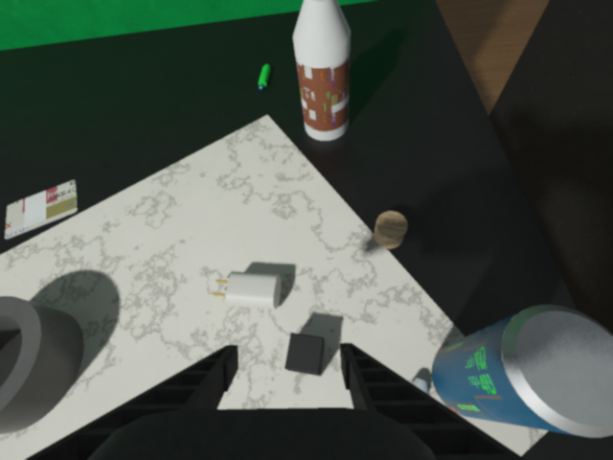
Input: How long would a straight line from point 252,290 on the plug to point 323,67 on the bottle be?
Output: 8.9 inches
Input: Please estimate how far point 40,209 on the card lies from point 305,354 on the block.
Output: 14.8 inches
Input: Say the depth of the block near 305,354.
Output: 9.6 inches
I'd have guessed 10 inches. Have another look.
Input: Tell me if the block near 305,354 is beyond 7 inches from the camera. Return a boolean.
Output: true
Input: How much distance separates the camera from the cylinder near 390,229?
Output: 11.5 inches
